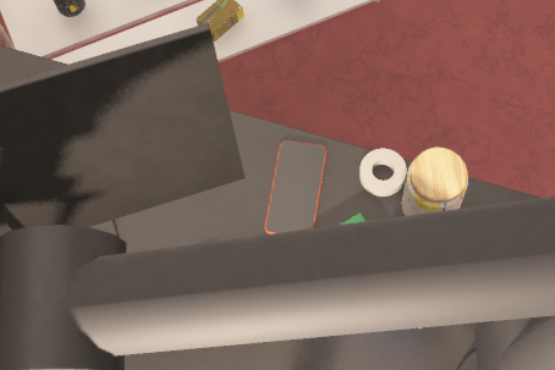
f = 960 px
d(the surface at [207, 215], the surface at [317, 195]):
15.8 cm
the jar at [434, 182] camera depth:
123.9 cm
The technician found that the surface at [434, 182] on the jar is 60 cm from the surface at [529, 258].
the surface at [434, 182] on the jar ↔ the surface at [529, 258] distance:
60 cm
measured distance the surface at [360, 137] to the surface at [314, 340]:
116.2 cm
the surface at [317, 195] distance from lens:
134.3 cm
